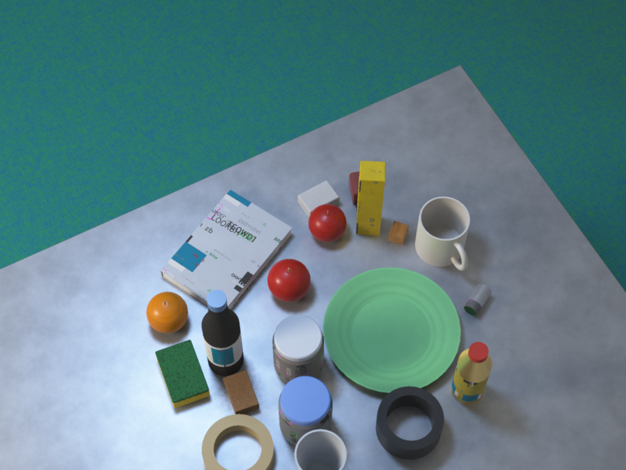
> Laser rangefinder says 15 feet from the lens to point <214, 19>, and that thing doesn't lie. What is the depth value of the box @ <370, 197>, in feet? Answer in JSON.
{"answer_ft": 9.1}
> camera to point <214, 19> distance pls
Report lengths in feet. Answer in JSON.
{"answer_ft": 15}
